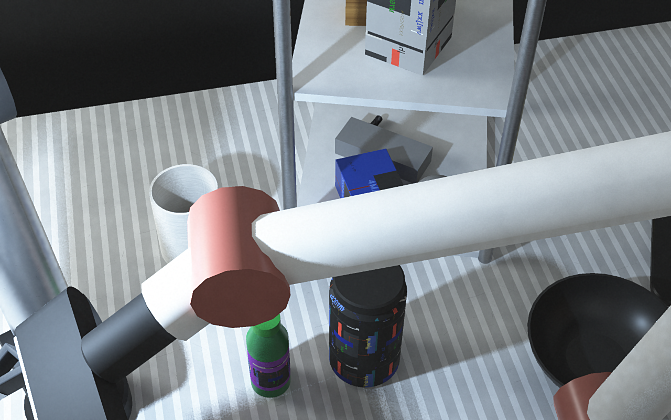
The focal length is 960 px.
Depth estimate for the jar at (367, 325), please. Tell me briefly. 96.3 centimetres from the camera.
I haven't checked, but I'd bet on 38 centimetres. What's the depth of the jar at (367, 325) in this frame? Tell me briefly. That's 96.3 centimetres.
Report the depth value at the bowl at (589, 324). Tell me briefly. Approximately 111.2 centimetres.
